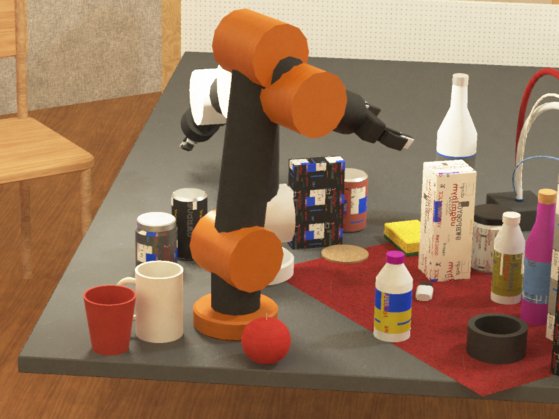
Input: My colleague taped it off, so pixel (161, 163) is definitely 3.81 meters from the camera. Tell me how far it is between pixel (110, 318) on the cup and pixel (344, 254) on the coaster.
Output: 0.62 meters
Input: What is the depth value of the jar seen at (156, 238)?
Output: 3.18 meters
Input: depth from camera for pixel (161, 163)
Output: 3.81 meters
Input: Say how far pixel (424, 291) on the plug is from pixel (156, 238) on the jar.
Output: 0.49 meters
